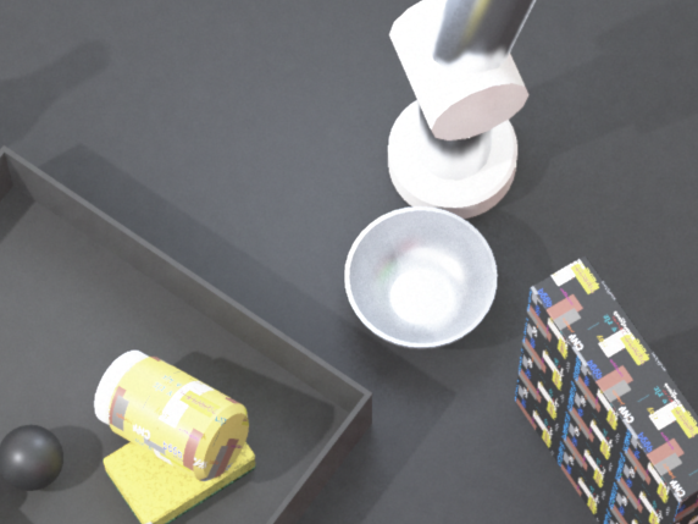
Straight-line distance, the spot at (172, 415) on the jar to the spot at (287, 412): 14 centimetres.
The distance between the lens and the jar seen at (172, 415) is 244 centimetres.
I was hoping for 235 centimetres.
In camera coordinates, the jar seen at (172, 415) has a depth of 244 centimetres.
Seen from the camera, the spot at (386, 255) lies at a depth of 259 centimetres.
